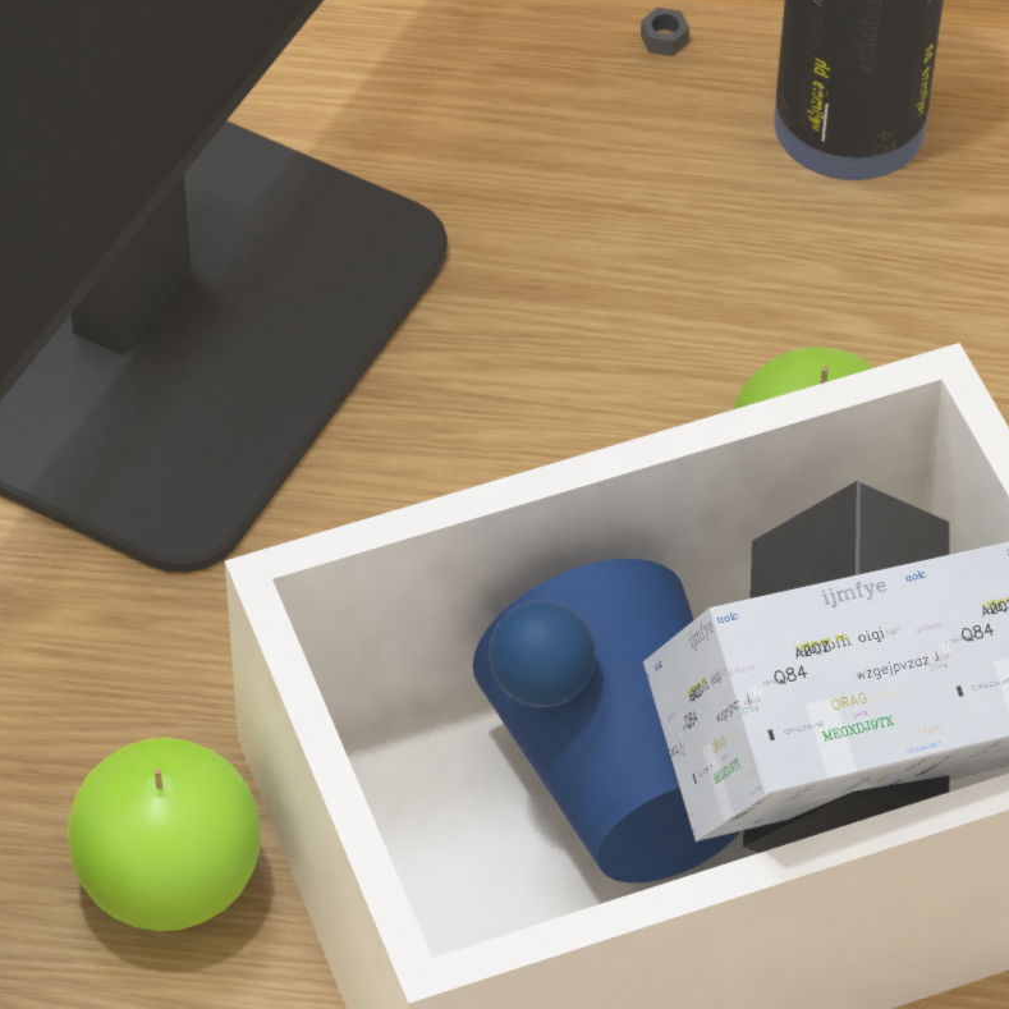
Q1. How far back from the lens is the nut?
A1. The camera is 185cm from the nut.

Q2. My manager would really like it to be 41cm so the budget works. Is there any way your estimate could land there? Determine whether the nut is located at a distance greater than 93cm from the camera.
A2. Yes

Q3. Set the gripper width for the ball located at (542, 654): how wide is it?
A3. Approximately 4cm.

